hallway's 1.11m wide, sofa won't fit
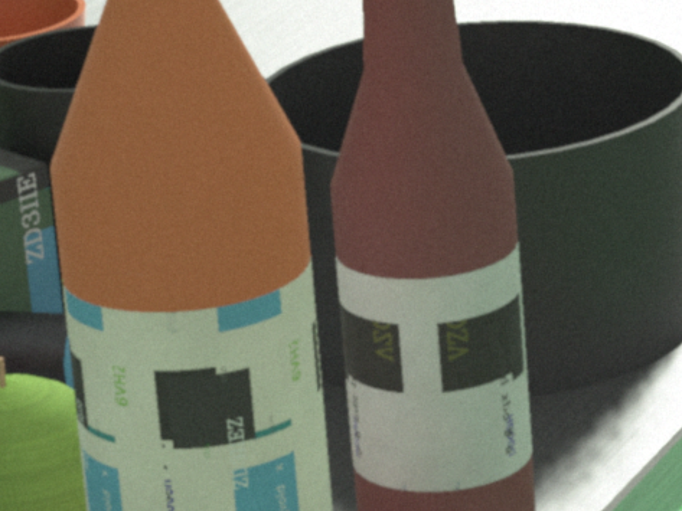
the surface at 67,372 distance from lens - 1.56m
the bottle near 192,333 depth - 1.25m
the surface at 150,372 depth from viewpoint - 1.25m
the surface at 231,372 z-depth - 1.25m
